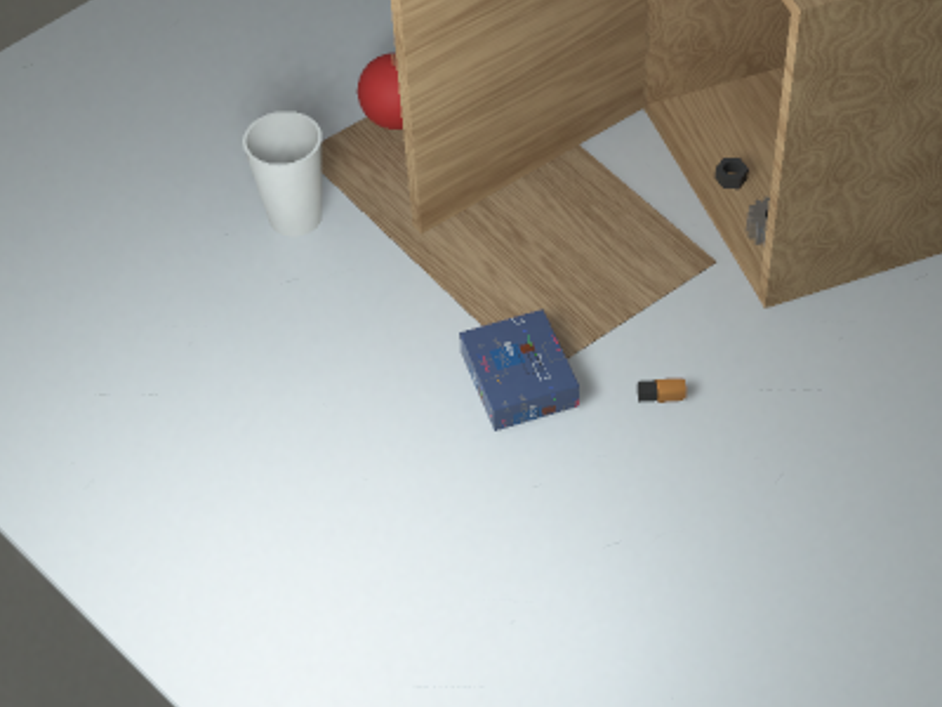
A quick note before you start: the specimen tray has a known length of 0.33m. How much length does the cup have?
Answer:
0.11m
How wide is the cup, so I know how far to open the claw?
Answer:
0.06m
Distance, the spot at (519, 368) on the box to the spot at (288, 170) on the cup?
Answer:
0.26m
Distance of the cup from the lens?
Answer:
1.59m
